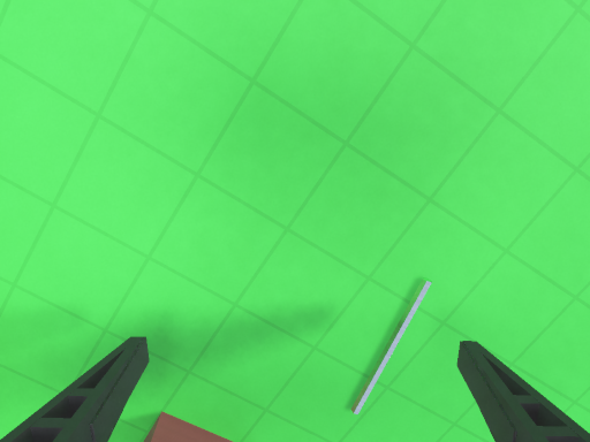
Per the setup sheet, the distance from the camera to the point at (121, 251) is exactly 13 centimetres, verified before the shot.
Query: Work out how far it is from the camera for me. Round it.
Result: 13 centimetres
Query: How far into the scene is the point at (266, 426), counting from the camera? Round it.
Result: 15 centimetres
